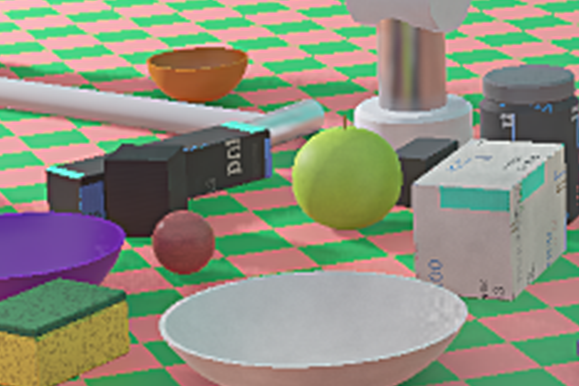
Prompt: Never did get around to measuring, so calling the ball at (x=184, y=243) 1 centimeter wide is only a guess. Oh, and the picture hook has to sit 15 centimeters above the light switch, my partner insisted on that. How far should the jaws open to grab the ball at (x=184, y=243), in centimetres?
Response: 4 centimeters

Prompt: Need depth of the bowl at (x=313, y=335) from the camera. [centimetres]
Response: 171 centimeters

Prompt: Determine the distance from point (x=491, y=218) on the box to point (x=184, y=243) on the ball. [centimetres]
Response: 21 centimeters

